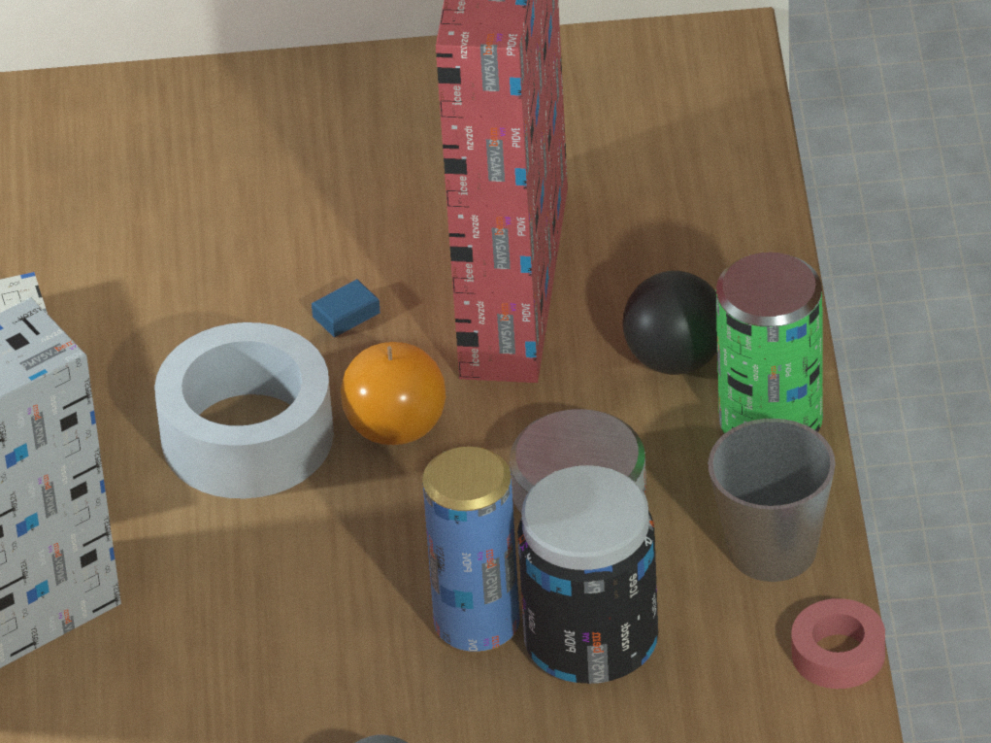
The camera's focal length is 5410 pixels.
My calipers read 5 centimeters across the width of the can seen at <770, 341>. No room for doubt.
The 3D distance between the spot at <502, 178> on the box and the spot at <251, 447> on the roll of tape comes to 18 centimeters.
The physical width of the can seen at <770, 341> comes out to 5 centimeters.
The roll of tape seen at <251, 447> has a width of 8 centimeters.
